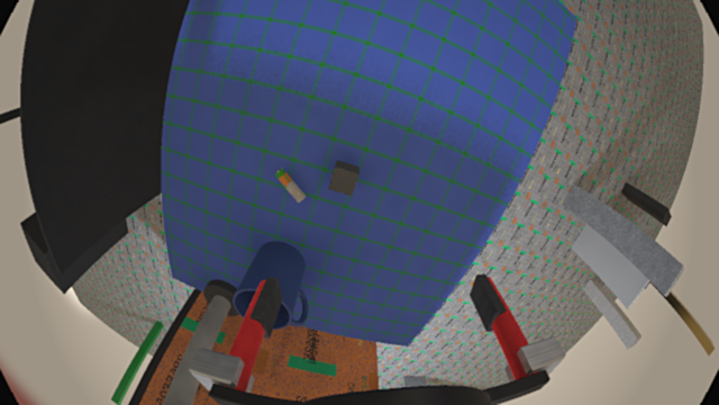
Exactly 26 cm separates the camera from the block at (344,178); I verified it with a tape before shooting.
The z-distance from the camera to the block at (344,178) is 26 cm.
